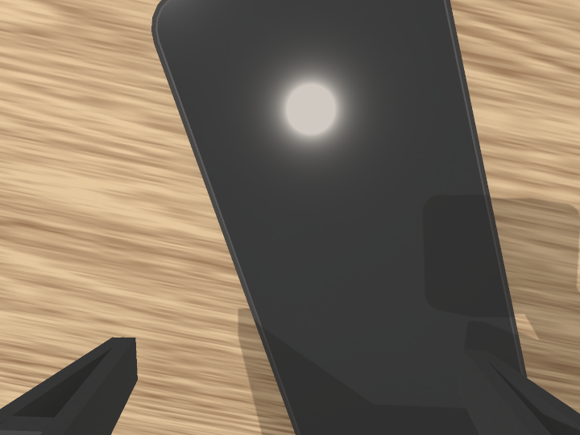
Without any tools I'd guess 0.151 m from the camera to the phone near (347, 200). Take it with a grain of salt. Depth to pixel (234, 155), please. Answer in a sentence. The depth of pixel (234, 155) is 0.121 m.
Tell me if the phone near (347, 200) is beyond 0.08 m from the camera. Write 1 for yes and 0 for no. 1
